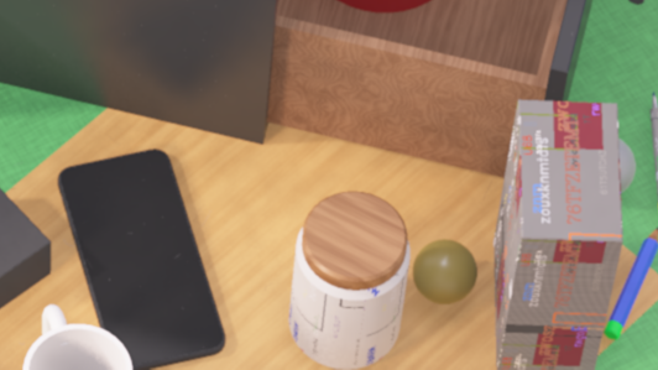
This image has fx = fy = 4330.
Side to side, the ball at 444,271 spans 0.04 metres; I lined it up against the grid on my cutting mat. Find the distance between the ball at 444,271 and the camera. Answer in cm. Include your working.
Physical size = 4.0 cm (given)
Opposite edges: (412, 271), (476, 271)
Apparent size = 476 - 412 = 64 px
Distance from the camera = focal length * physical size / apparent size = 4330 * 4.0 / 64 = 270.6 cm
